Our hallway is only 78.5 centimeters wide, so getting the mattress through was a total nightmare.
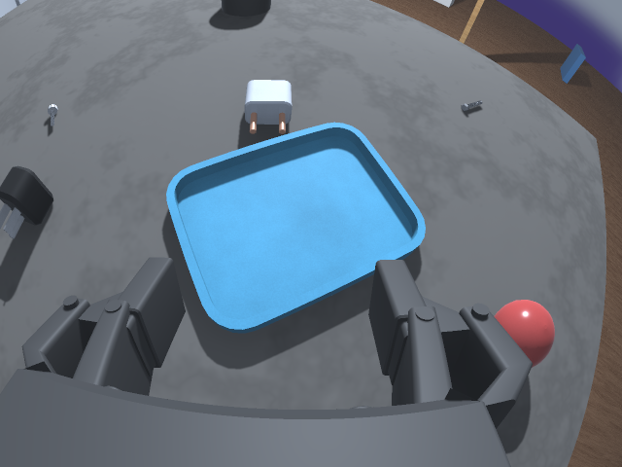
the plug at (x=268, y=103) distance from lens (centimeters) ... 19.6
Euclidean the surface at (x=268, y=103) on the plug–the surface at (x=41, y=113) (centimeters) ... 21.9
